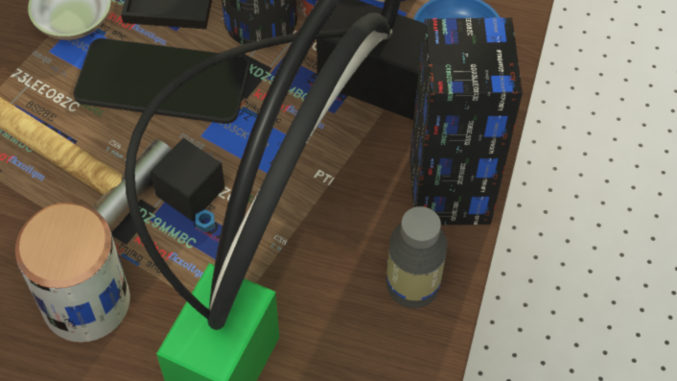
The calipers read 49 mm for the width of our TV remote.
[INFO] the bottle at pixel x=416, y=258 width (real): 44 mm.
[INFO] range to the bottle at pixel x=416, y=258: 902 mm.
